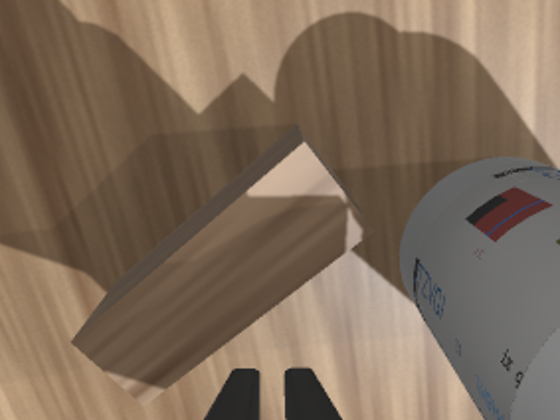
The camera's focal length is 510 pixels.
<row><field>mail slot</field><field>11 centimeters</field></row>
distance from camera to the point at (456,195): 11.5 centimeters
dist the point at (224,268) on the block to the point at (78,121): 5.5 centimeters
